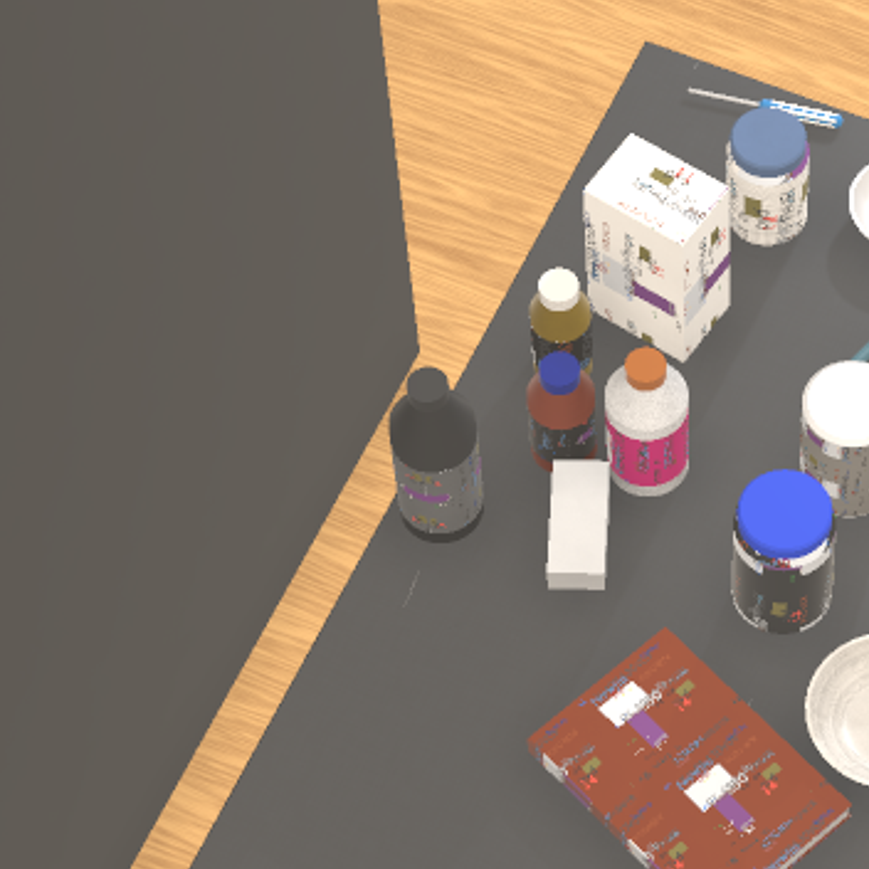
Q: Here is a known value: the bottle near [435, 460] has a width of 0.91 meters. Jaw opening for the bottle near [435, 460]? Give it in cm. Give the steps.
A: 0.91 meters can't be right, so I'll go by the picture.
Distance ≈ 275.9 cm
Opposite edges: (394, 459), (477, 451)
Apparent span = √((477 - 394)² + (459 - 451)²) = 83 px
Focal length ≈ 3830 px
Real span = distance · apparent span / focal length = 275.9 · 83 / 3830 = 6.0 cm
